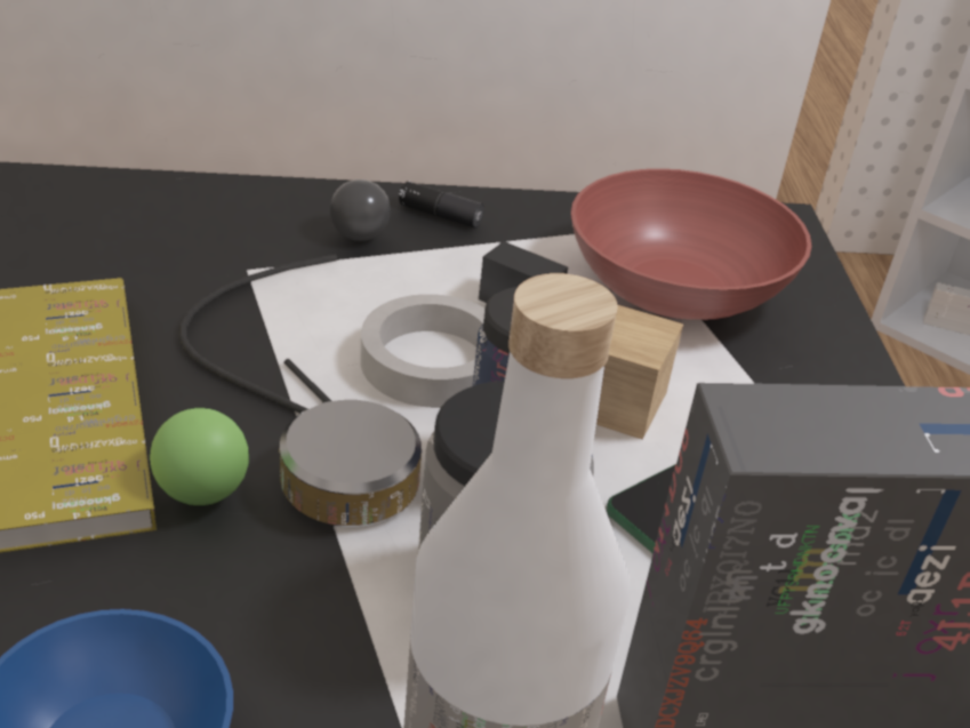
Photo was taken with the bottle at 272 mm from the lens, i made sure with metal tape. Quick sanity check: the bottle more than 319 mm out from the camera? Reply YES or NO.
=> NO.
